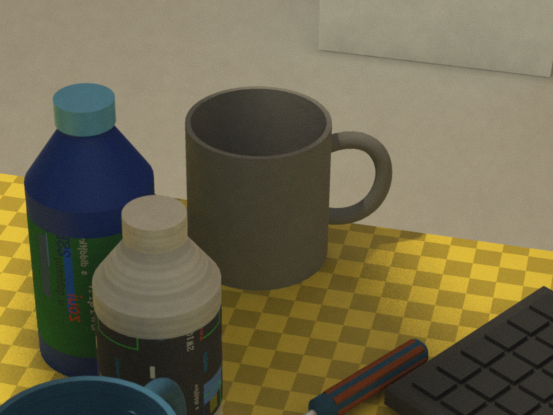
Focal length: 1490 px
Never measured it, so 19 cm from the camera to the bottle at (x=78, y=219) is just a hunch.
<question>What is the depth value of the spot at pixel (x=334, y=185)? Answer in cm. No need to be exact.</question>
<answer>208</answer>
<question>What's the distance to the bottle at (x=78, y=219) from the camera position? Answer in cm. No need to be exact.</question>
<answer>72</answer>
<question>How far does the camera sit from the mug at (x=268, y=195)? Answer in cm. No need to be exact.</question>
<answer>81</answer>
